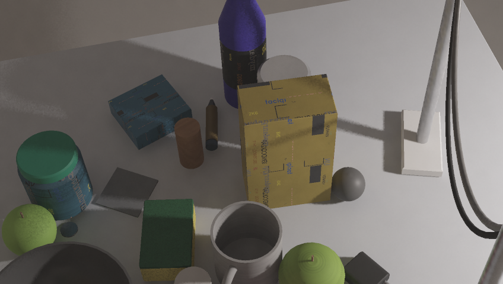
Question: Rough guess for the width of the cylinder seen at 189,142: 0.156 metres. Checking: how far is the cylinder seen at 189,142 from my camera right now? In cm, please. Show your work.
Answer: Physical size ≈ 3.1 cm
Opposite edges: (177, 145), (201, 141)
Size in the image = √((201 − 177)² + (145 − 141)²) = 24 px
Focal length ≈ 790 px
Distance = focal length × physical size ÷ size in the image = 790 × 3.1 ÷ 24 = 102.0 cm
